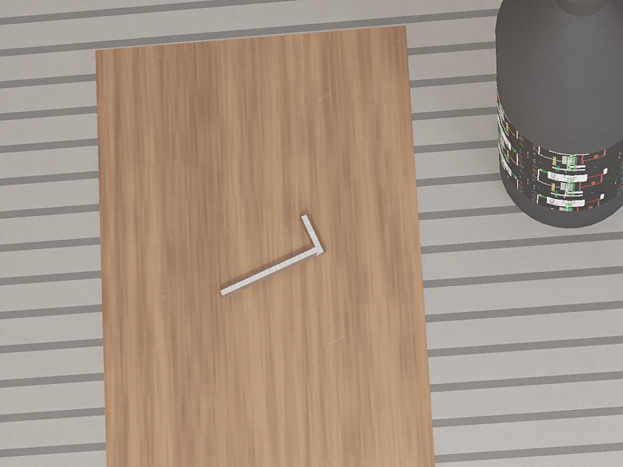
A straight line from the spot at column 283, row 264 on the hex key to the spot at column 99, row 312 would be 4.7 inches long.
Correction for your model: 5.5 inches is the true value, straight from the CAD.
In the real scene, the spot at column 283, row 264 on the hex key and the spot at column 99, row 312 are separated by 5.5 inches, point to point.
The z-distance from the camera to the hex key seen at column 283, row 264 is 64 inches.
